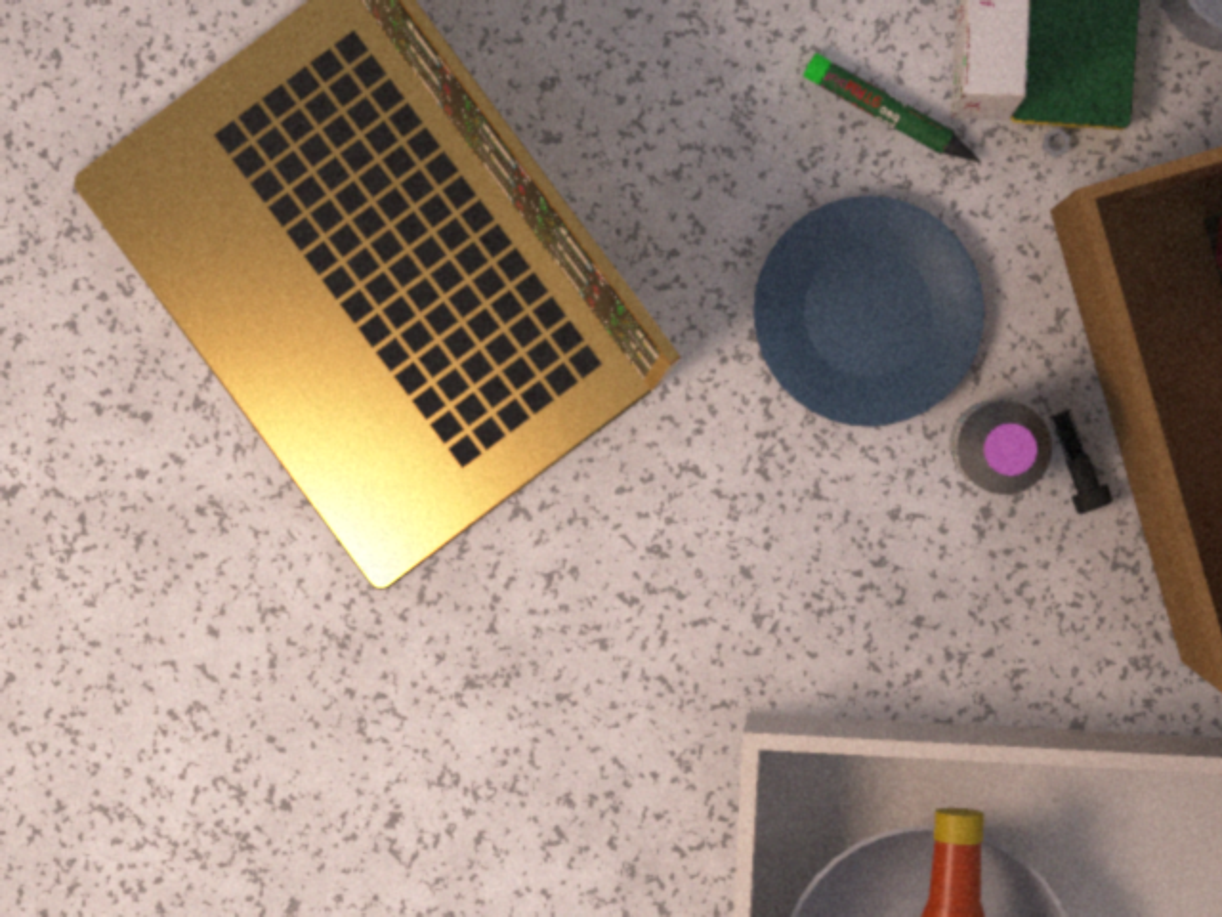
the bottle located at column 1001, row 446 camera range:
1.89 metres
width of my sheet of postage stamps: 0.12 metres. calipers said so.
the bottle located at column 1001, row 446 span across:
0.06 metres
